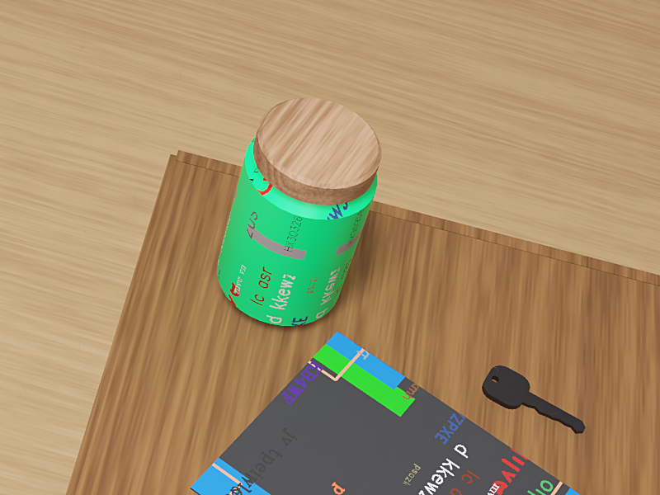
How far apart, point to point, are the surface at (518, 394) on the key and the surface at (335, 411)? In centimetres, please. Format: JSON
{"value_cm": 10.4}
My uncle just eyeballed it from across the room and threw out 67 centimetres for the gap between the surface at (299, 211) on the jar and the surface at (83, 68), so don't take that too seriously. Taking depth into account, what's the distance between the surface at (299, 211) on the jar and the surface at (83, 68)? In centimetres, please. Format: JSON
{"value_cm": 65.9}
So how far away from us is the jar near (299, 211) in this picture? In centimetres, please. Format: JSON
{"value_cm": 70.8}
